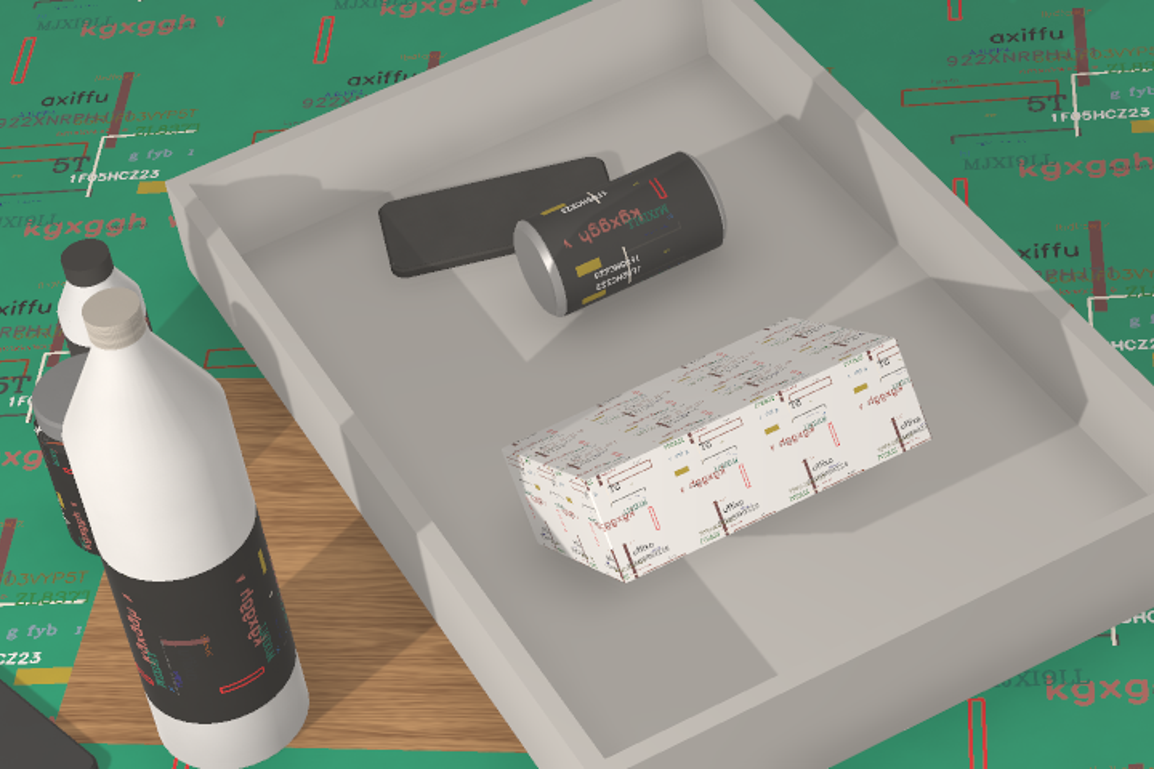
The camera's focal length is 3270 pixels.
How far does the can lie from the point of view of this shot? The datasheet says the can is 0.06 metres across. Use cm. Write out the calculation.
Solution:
Real span = 6.0 cm, as given
Opposite edges: (600, 187), (641, 281)
Span in the image = √((641 - 600)² + (281 - 187)²) = 103 px
Distance = focal length · real span / span in the image = 3270 · 6.0 / 103 = 190.5 cm
